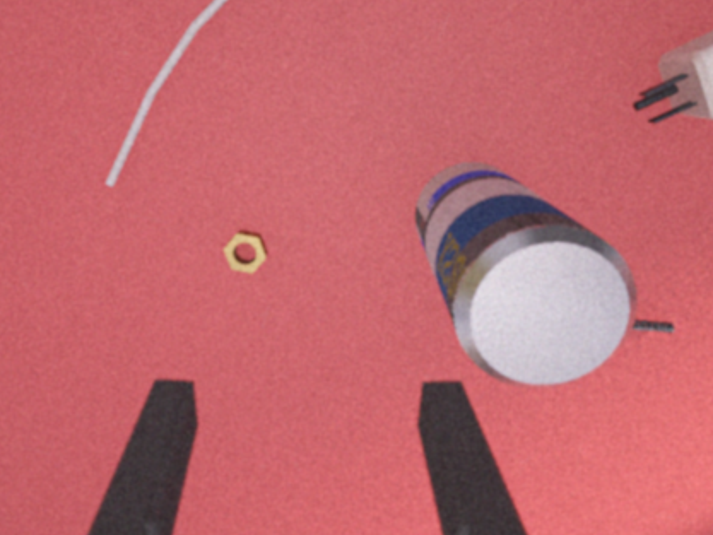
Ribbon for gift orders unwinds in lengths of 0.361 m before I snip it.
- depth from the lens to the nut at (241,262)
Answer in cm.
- Around 30.9 cm.
